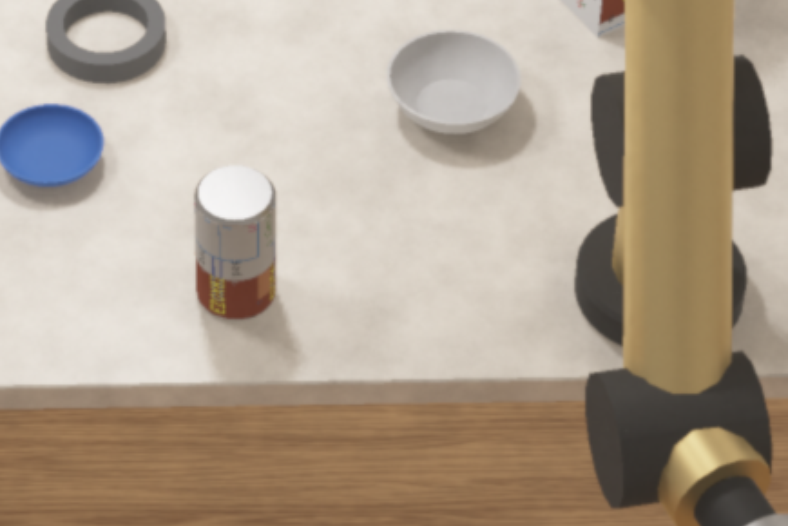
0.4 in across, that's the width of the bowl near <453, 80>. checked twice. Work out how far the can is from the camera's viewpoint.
8.2ft
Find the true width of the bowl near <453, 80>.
That 0.4 in doesn't fit this picture. I'd estimate 0.4ft.
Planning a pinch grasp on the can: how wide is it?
0.2ft
